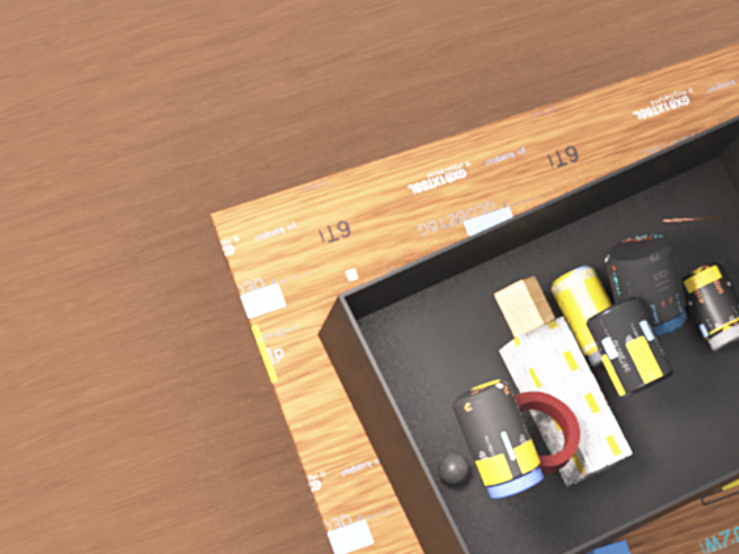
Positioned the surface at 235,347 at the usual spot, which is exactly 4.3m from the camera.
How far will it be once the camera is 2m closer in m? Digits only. 2.3
